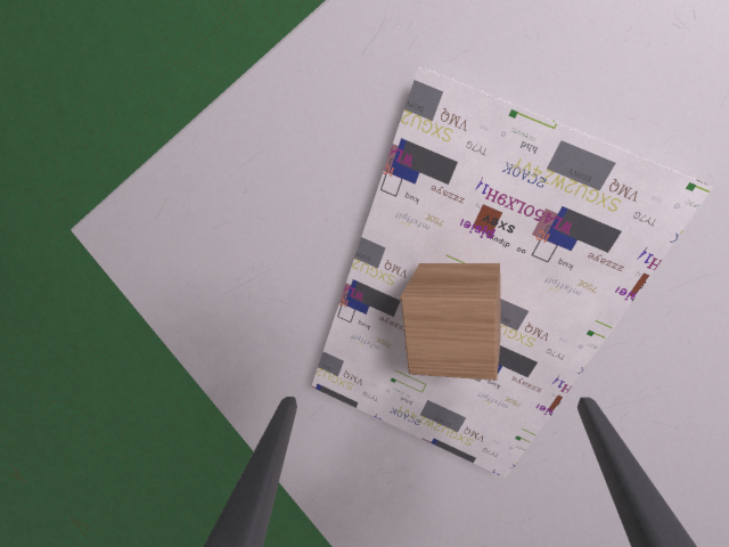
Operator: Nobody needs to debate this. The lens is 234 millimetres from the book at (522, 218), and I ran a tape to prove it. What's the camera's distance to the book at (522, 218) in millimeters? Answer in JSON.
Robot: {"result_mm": 234}
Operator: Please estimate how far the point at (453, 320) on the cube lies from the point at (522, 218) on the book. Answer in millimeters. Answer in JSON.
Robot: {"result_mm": 70}
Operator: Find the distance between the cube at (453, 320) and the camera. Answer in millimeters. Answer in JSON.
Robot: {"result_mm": 219}
